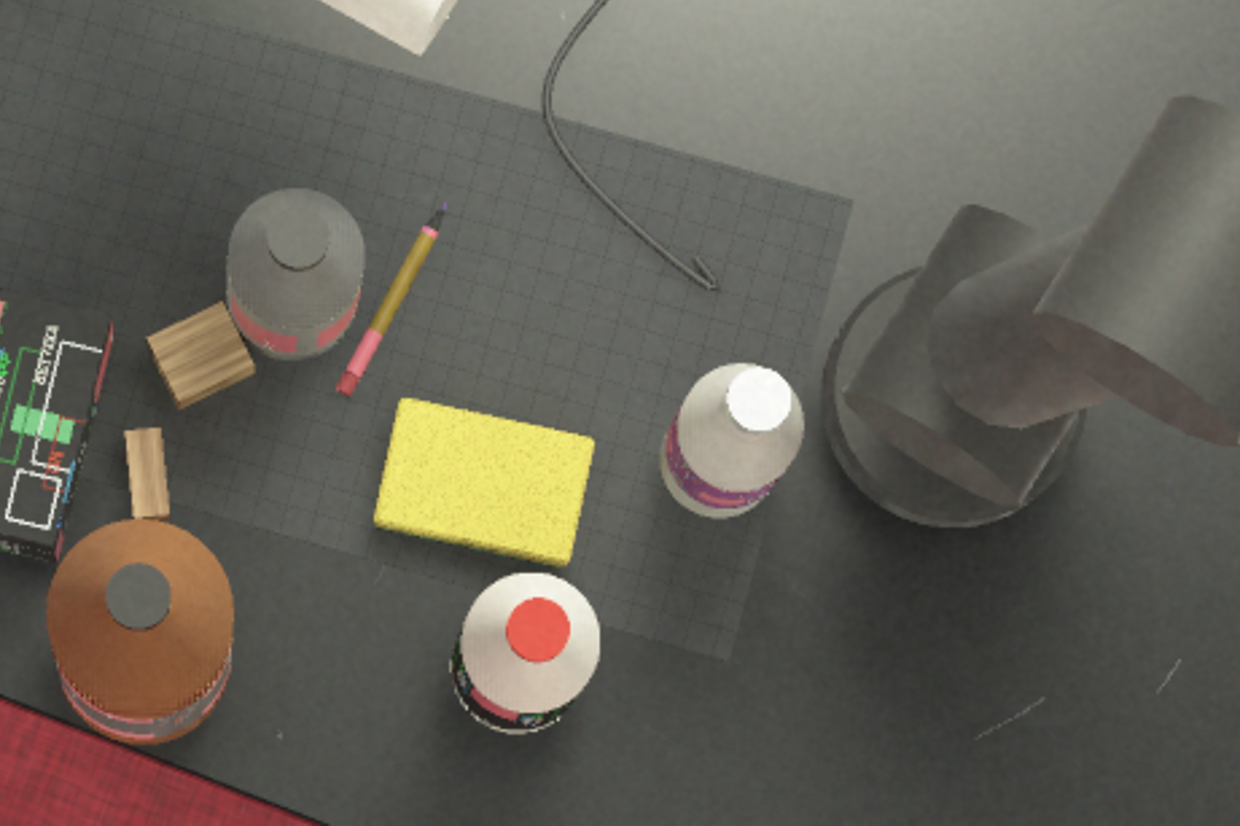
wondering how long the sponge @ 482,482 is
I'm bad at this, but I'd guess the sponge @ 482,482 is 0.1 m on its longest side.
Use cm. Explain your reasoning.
Depth: about 312.1 cm
Edge pixels: (388, 462), (580, 504)
Span in the image = sqrt((580 - 388)^2 + (504 - 462)^2) = 197 px
Focal length: about 6190 px
Real span = depth * span in the image / focal length = 312.1 * 197 / 6190 = 9.9 cm
